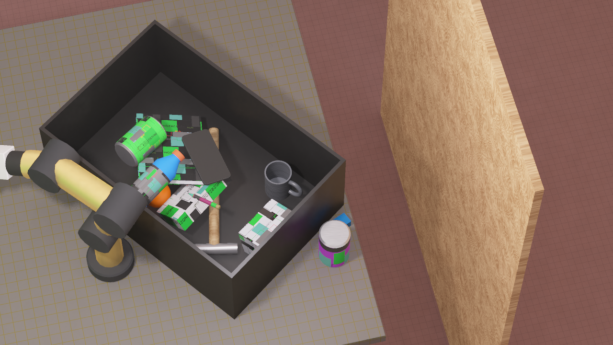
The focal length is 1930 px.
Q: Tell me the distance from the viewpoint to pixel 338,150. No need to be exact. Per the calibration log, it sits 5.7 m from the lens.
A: 5.7 m
